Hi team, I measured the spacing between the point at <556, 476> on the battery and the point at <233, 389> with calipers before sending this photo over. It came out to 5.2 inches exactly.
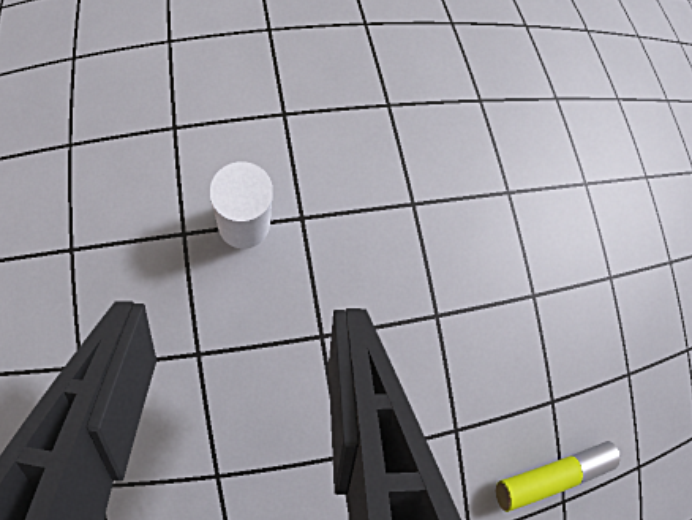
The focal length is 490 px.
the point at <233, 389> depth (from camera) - 6.8 inches
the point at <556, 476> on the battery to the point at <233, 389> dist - 5.2 inches
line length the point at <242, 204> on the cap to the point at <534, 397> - 5.5 inches
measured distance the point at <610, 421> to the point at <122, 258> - 8.7 inches
